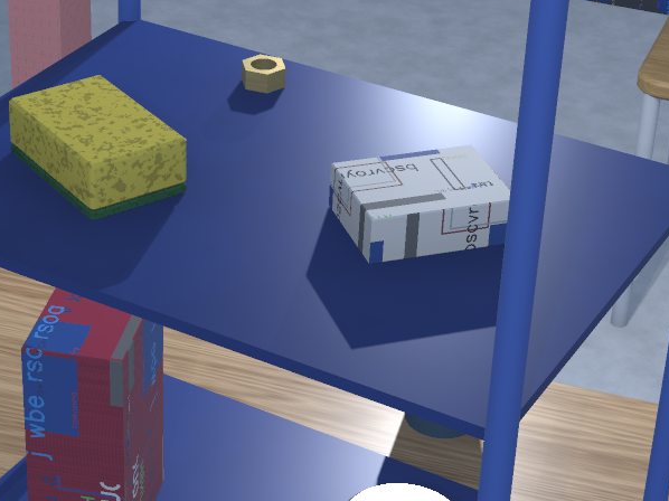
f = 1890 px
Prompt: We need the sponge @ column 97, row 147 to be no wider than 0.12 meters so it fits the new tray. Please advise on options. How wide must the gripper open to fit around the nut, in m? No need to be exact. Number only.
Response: 0.03

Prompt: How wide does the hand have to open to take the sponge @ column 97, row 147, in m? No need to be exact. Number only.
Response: 0.07

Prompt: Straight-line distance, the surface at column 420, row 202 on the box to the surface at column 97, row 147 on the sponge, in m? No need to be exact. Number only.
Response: 0.18

